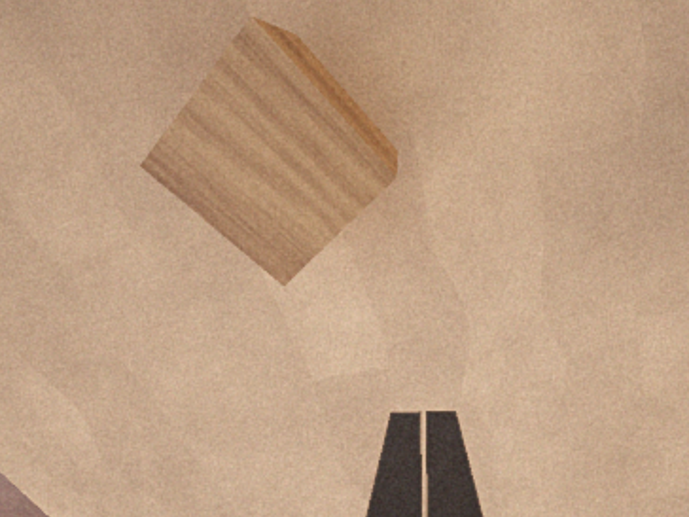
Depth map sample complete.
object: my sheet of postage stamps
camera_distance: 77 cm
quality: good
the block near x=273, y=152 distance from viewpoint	9 cm
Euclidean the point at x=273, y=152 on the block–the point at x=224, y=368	9.2 cm
